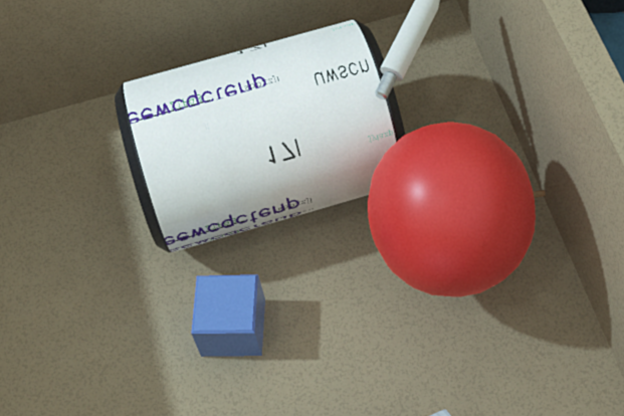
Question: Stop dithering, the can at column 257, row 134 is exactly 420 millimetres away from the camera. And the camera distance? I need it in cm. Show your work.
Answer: Depth = 42.0 cm (given)
Answer: 42.0 cm
